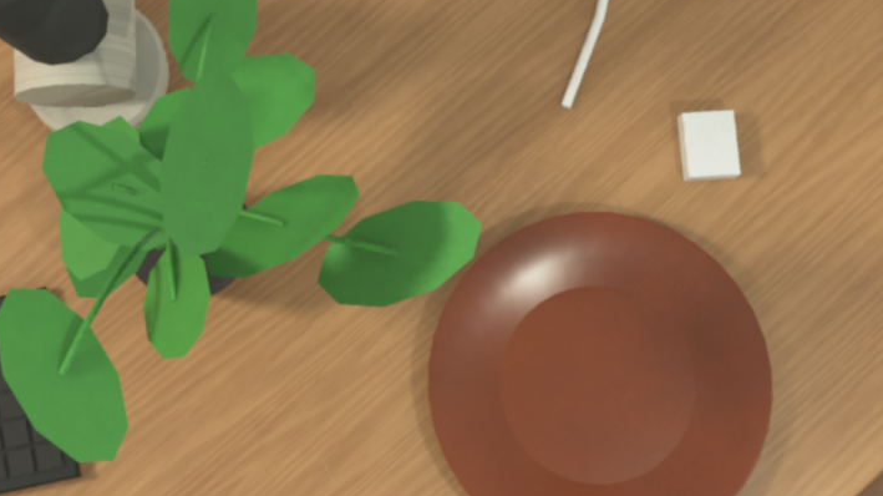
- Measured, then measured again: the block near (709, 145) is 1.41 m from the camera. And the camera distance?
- 1.41 m.
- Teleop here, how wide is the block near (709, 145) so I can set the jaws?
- Approx. 0.04 m.
